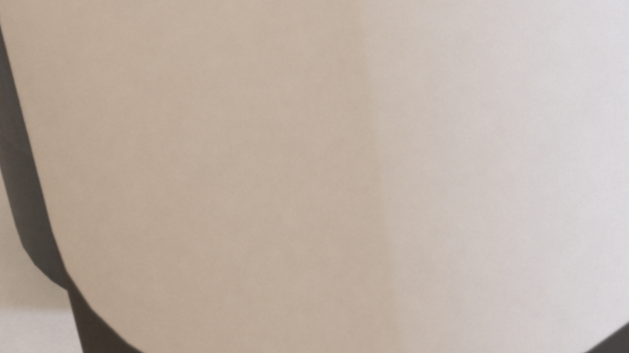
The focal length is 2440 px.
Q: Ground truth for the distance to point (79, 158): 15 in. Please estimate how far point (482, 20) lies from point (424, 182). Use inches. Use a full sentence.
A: From point (482, 20) to point (424, 182) it is 1.2 in.
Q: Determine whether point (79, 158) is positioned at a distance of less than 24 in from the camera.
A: Yes
